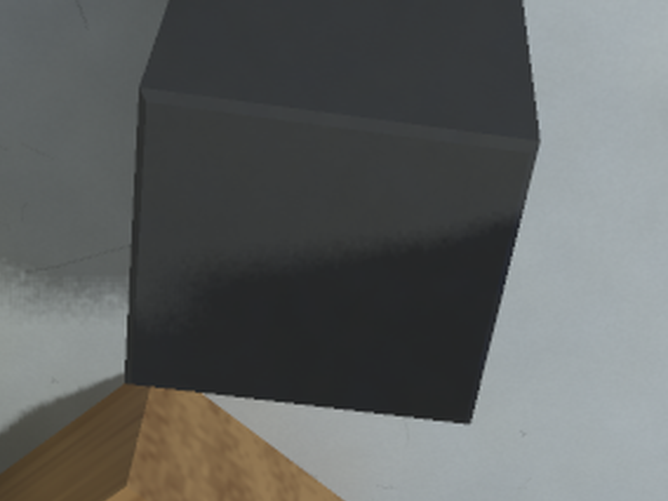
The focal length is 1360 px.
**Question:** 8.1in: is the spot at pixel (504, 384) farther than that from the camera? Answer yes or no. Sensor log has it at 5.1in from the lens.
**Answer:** no

